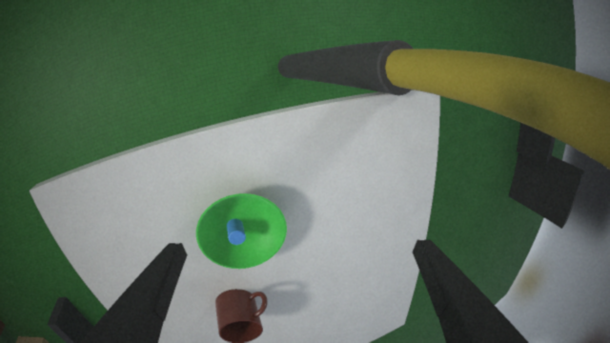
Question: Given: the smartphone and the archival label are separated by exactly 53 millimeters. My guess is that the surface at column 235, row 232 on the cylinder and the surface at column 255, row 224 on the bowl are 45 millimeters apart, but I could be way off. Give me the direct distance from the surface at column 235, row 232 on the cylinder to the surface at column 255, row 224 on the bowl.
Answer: Around 51 millimeters

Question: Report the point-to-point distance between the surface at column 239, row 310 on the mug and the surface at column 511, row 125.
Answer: Around 2240 millimeters

